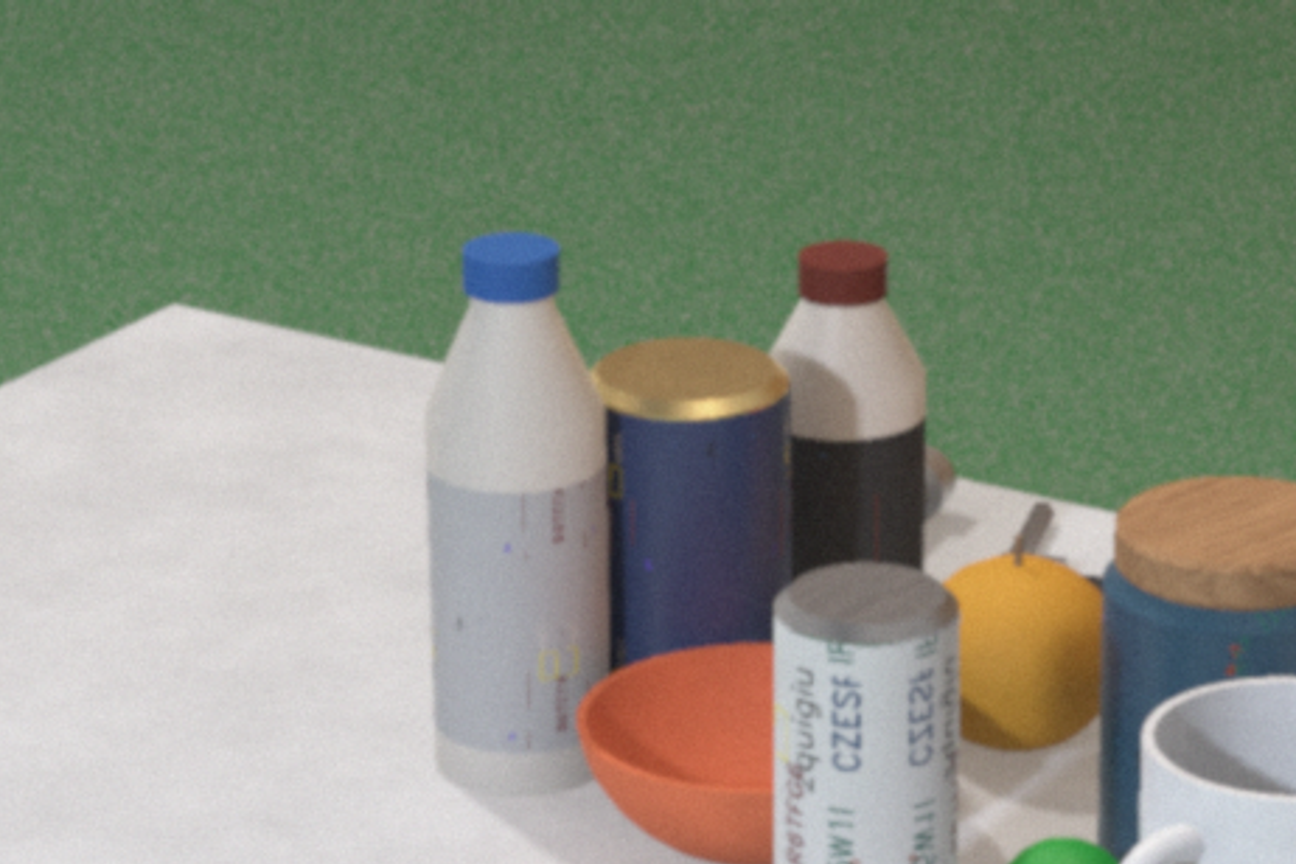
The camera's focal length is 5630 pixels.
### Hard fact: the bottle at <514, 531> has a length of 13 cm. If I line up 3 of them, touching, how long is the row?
39 cm

